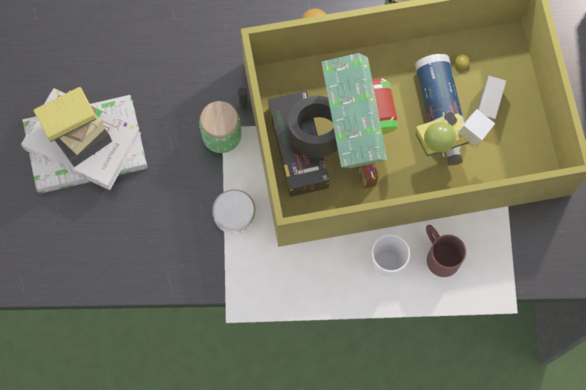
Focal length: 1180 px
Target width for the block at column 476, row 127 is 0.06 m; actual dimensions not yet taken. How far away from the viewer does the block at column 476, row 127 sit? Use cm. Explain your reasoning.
Real size ≈ 4.4 cm
Edge pixels: (467, 120), (485, 135)
Apparent size = sqrt((485 - 467)^2 + (135 - 120)^2) = 23 px
Distance = focal length * real size / apparent size = 1180 * 4.4 / 23 = 225.7 cm
